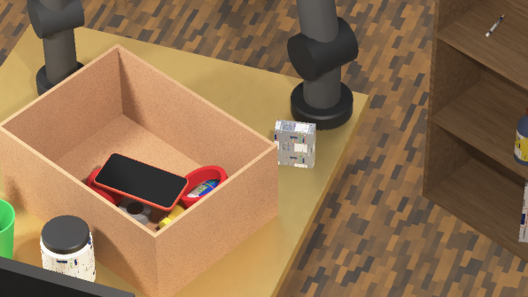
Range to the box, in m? 3.61 metres.
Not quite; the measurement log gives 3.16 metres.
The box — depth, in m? 3.16 metres.
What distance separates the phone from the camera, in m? 3.08 metres.
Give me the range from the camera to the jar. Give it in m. 2.95 metres.
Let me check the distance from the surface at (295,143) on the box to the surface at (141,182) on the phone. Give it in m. 0.26 metres.
